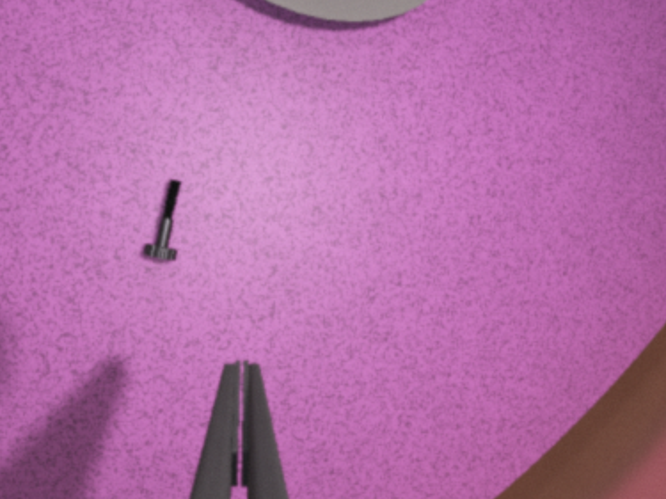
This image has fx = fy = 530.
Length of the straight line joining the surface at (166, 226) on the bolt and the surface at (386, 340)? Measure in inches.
~6 inches
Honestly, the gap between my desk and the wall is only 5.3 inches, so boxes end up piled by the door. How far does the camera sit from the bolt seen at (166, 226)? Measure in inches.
Maybe 11 inches.
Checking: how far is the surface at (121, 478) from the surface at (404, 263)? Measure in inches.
They're about 9 inches apart.
